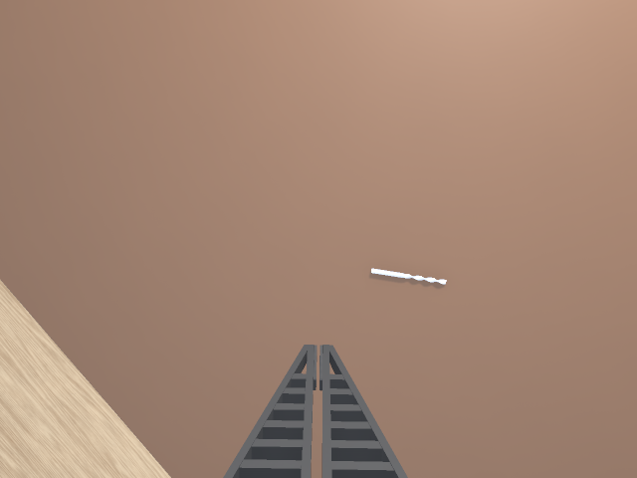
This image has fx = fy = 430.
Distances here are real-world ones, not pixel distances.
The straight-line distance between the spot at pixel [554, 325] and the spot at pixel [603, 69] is 8.4 inches.
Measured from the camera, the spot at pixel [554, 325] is 14.3 inches away.
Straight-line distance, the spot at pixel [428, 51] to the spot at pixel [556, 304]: 9.4 inches.
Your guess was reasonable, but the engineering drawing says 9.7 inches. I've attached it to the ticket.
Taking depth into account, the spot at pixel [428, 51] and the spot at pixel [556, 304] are 9.7 inches apart.
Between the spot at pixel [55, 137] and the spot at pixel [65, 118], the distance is 0.9 inches.
